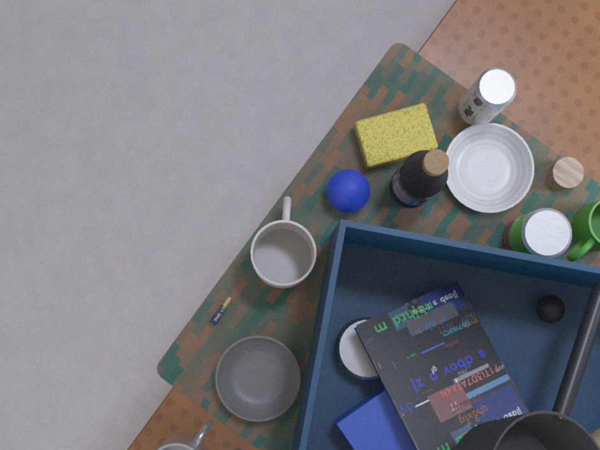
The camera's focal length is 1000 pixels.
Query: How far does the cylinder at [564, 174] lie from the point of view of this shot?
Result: Depth: 1.38 m.
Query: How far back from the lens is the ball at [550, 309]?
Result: The depth is 1.36 m.
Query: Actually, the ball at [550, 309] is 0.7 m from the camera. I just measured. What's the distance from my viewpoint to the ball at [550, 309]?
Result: No need to estimate: it's 0.7 m.
